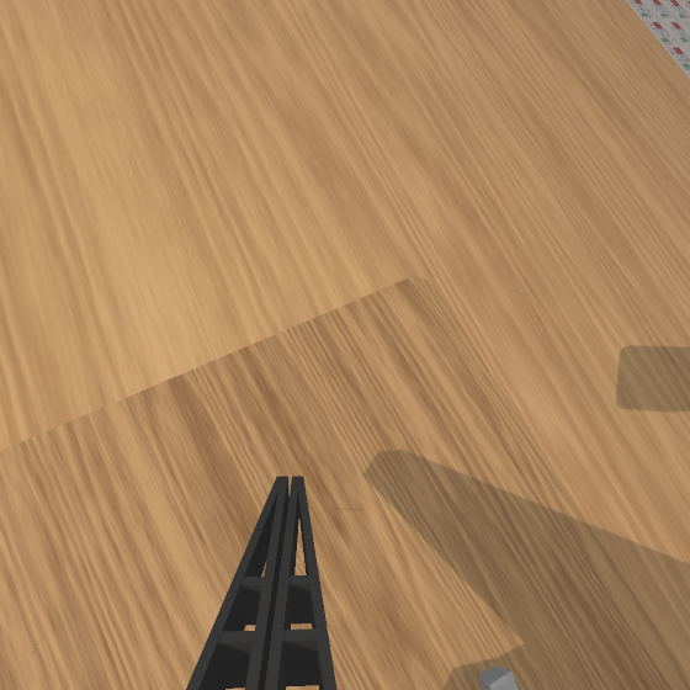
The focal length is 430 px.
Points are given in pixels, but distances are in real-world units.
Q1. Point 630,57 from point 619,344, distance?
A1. About 24.8 centimetres.

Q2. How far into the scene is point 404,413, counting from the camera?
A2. Roughly 14.9 centimetres.

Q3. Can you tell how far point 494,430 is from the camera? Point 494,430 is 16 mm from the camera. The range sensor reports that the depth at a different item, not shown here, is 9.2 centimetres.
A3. I think there's been a mix-up: it looks like 15.7 centimetres, not 16 mm.

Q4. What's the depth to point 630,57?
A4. Estimated at 30.6 centimetres.

